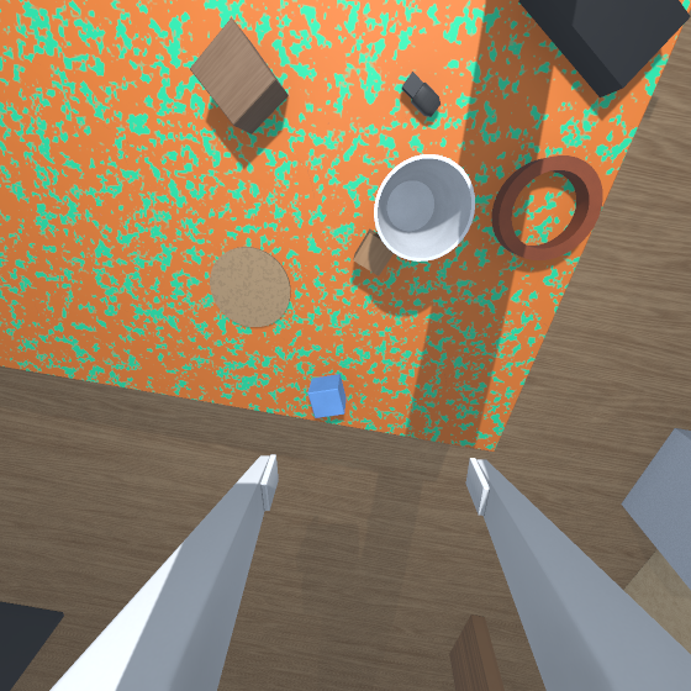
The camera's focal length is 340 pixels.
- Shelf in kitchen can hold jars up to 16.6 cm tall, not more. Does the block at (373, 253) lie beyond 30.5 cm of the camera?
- yes
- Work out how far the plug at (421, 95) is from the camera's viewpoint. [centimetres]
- 32.5 cm
